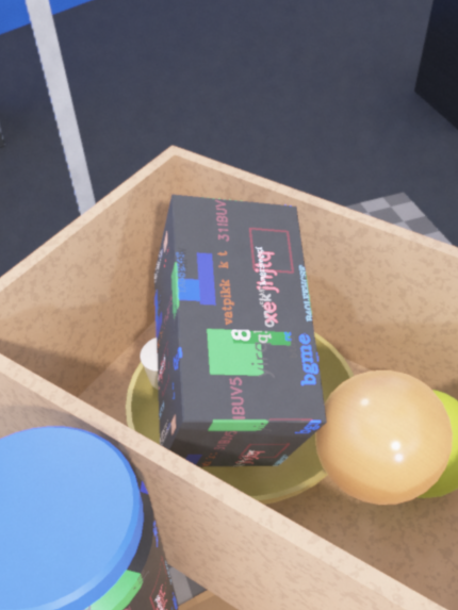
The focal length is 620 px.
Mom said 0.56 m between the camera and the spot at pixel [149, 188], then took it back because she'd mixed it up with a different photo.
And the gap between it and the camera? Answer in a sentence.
The spot at pixel [149, 188] sits 0.412 m from the camera.
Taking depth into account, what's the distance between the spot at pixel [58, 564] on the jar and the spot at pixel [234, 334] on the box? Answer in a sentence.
The direct distance between the spot at pixel [58, 564] on the jar and the spot at pixel [234, 334] on the box works out to 0.134 m.
